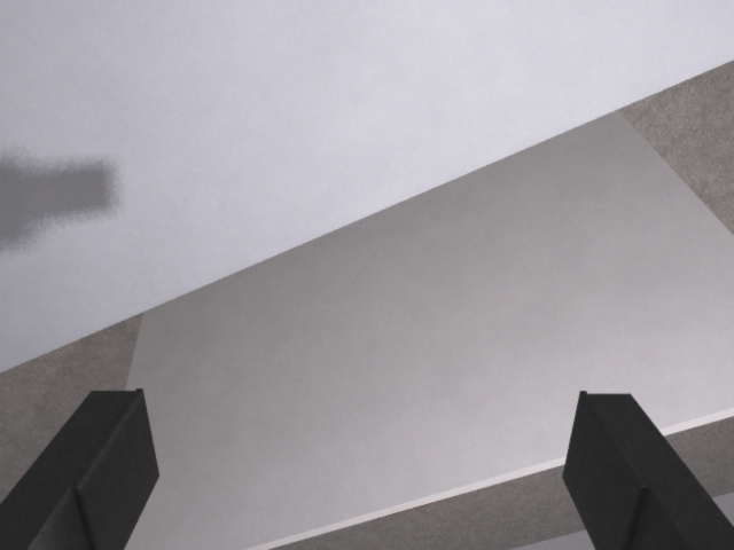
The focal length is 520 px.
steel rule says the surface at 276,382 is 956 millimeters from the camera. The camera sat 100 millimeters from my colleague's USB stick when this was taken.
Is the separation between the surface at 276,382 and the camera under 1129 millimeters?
Yes
